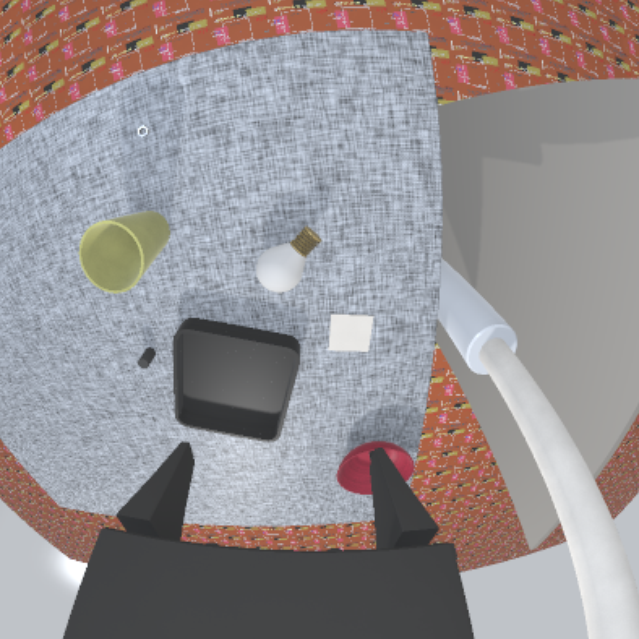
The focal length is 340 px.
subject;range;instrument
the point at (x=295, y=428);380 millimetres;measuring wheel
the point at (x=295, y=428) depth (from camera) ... 380 millimetres
